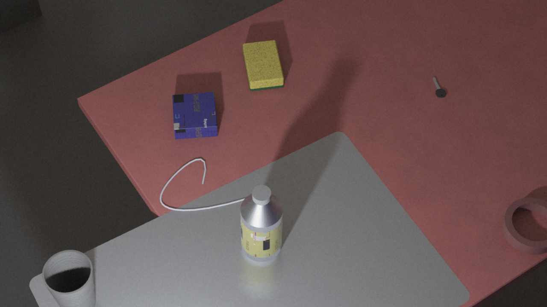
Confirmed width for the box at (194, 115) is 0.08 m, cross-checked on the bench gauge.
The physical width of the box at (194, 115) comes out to 0.08 m.
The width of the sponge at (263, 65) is 0.07 m.
